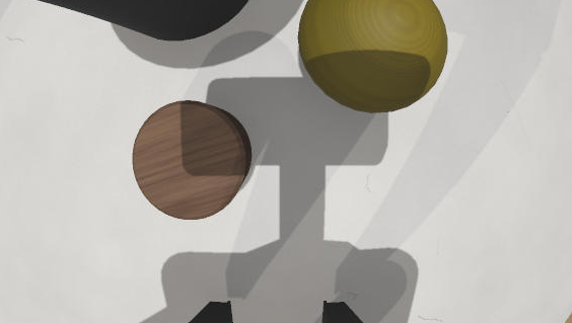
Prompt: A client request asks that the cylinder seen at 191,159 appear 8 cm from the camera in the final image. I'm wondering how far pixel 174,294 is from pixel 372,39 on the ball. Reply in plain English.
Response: The segment joining pixel 372,39 on the ball and pixel 174,294 has a length of 11 cm.

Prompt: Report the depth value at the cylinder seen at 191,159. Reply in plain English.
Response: The distance from the camera to the cylinder seen at 191,159 is 7 cm.

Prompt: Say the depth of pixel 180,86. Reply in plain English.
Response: Along the camera's viewing axis, pixel 180,86 is 9 cm out.

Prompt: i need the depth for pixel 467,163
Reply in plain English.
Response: The range from the camera to pixel 467,163 is 10 cm.

